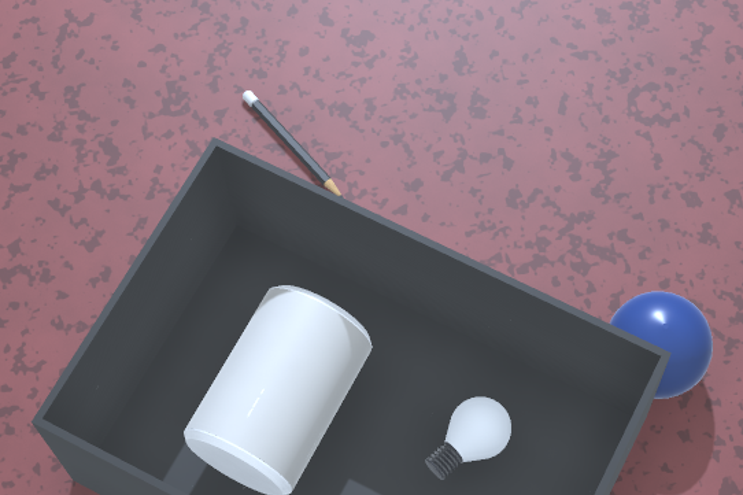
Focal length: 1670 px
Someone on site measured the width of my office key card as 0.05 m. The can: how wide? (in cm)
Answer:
7.2cm.
